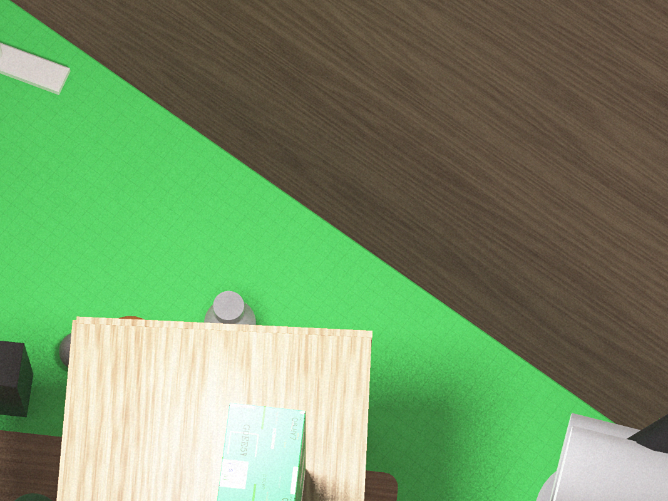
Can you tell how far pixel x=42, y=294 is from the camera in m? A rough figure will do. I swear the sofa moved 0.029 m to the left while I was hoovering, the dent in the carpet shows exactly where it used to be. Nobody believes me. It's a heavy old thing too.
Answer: Around 2.7 m.
